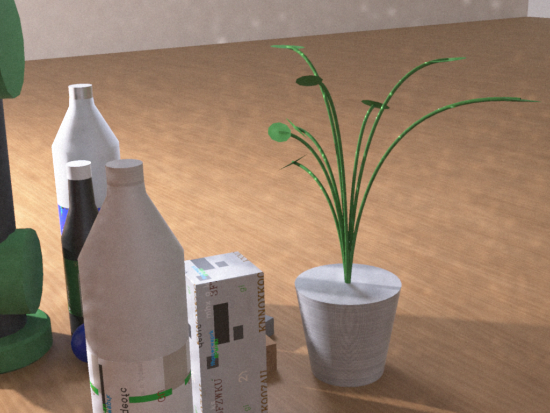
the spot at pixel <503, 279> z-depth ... 1.206 m
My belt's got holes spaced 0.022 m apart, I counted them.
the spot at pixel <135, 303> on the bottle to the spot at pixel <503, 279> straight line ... 0.721 m
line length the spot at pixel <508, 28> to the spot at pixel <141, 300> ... 4.765 m
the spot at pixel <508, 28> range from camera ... 4.997 m
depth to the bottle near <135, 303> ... 0.645 m
